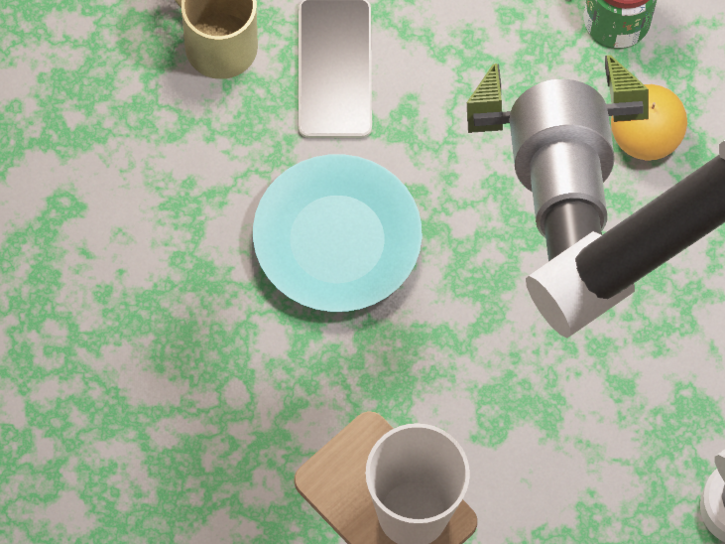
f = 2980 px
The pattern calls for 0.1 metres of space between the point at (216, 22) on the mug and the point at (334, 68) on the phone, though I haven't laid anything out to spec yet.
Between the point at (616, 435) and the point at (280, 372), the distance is 0.31 metres.
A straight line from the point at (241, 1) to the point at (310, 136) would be 0.14 metres long.
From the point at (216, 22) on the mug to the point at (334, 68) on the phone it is 0.12 metres.
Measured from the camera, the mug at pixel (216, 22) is 2.85 metres away.
